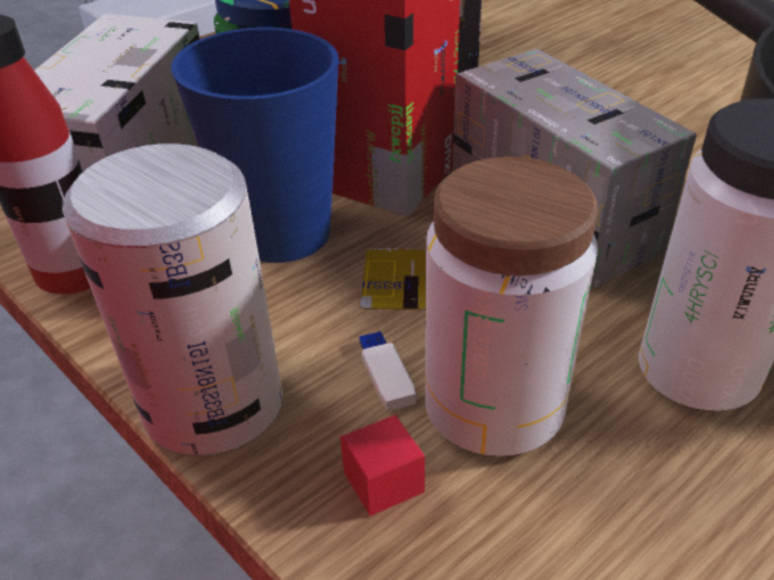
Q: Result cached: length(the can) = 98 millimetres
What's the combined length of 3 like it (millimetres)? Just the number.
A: 294
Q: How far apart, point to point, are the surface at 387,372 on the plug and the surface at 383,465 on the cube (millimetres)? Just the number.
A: 56
